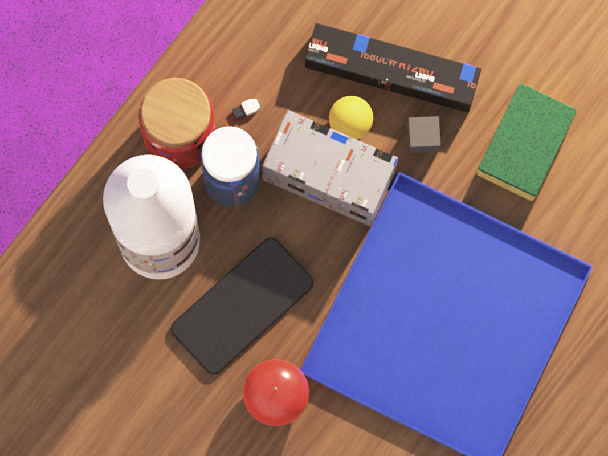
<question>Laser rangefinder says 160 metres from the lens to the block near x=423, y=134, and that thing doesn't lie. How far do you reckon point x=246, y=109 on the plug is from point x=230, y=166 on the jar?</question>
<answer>About 0.16 metres</answer>
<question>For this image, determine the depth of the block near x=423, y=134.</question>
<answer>Roughly 2.61 metres. The 160 metres figure must have the wrong number or unit.</answer>
